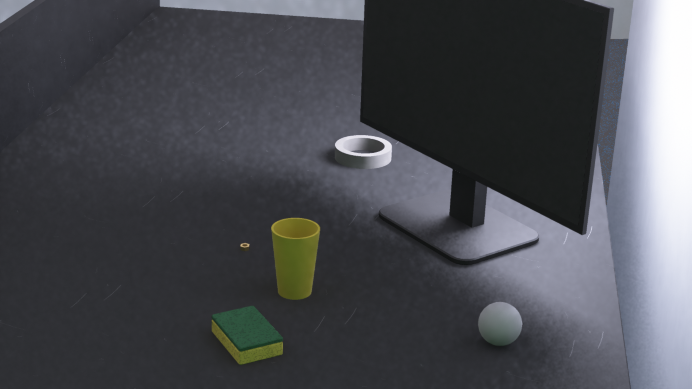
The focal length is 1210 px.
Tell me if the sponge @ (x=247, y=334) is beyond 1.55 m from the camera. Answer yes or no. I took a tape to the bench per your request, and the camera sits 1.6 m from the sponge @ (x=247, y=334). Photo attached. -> yes
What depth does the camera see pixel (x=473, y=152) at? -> 1.9 m
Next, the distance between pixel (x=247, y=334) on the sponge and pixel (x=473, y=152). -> 0.51 m
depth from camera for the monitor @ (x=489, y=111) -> 1.85 m
